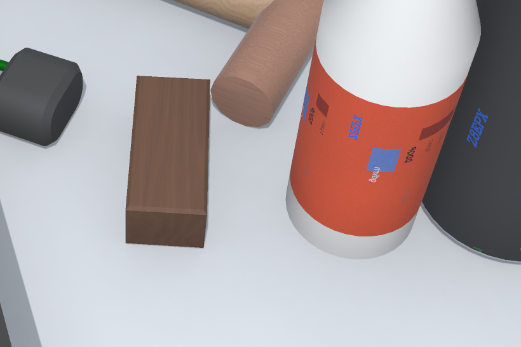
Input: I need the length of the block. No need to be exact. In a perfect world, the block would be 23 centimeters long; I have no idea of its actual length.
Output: 7 centimeters.
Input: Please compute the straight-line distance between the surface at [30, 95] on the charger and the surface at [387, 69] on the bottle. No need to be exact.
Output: 15 centimeters.
